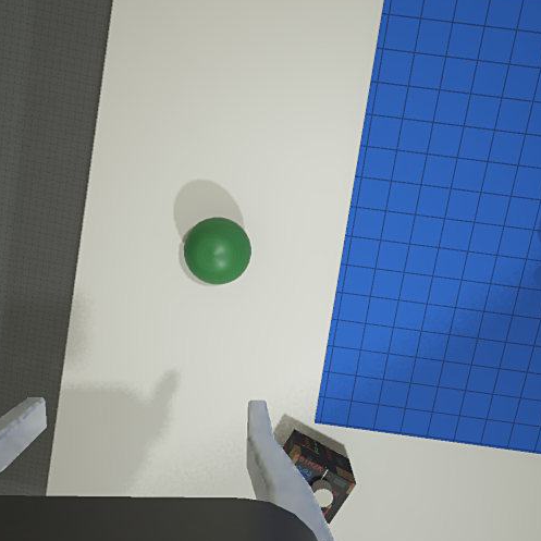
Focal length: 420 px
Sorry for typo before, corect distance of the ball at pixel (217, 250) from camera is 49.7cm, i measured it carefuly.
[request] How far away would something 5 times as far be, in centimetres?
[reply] Going by the figure you gave, it's 248.5cm.
